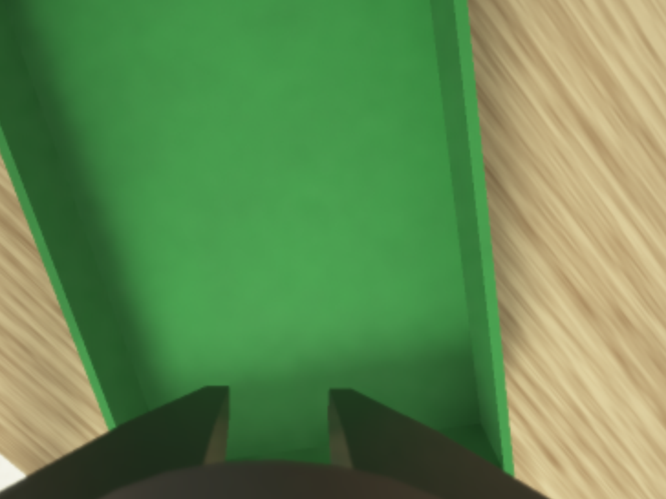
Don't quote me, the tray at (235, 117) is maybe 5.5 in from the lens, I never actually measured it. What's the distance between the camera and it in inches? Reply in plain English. Depth: 10 in.
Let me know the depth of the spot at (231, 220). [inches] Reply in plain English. It's 10.5 in away.
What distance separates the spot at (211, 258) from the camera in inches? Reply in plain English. The camera is 10.7 in from the spot at (211, 258).
